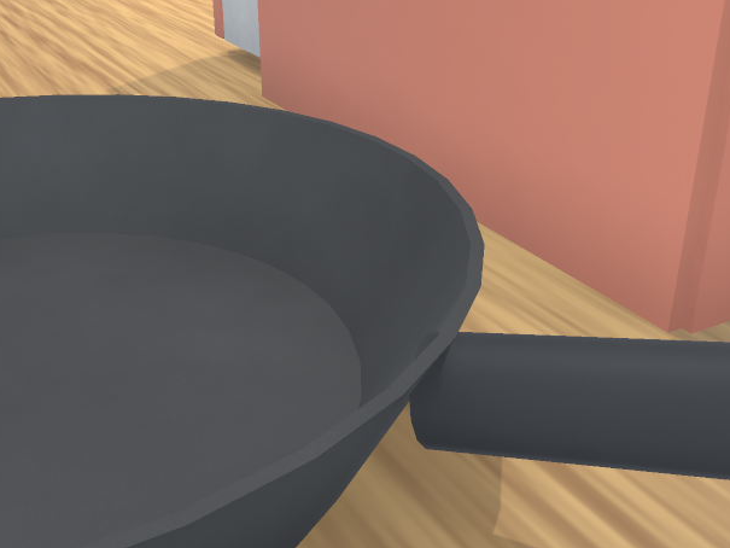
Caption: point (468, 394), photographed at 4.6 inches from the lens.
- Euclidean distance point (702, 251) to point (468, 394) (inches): 3.6
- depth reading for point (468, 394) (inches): 4.6
